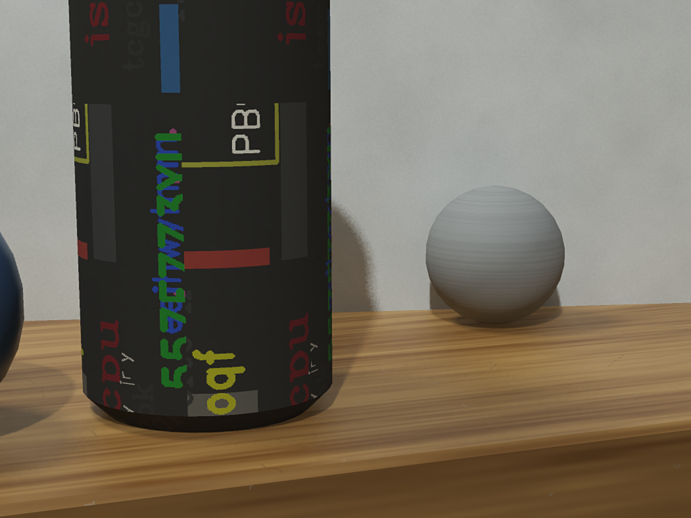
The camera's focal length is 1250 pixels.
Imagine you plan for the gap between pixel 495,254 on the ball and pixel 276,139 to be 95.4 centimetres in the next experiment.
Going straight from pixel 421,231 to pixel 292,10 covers 17.9 centimetres.
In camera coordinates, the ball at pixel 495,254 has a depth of 42.4 centimetres.
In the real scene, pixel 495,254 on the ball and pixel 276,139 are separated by 13.9 centimetres, point to point.
